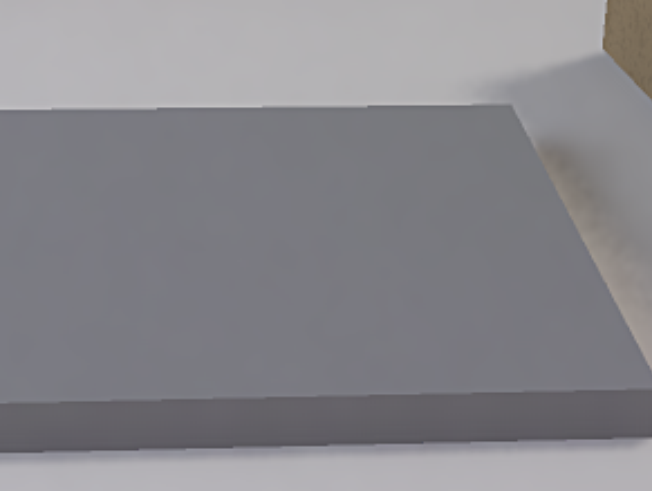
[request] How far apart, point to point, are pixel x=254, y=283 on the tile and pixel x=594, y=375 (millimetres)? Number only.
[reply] 53
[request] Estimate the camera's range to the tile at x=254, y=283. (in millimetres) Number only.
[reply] 459
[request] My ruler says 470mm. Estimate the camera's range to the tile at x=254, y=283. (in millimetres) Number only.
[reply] 470
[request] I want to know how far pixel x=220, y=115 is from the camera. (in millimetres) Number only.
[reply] 527
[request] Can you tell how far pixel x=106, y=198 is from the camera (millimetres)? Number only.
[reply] 495
